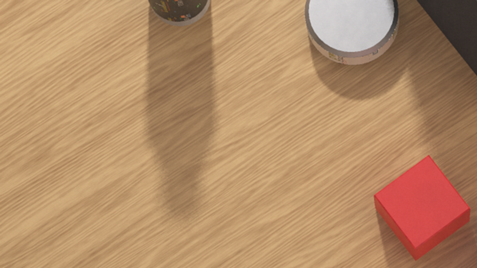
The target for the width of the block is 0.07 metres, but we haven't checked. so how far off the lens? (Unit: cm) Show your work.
True size ≈ 6.6 cm
Edges: (391, 230), (451, 185)
Size in the image = √((451 − 391)² + (230 − 185)²) = 75 px
Focal length ≈ 2210 px
Depth = focal length × true size / size in the image = 2210 × 6.6 / 75 = 194.5 cm
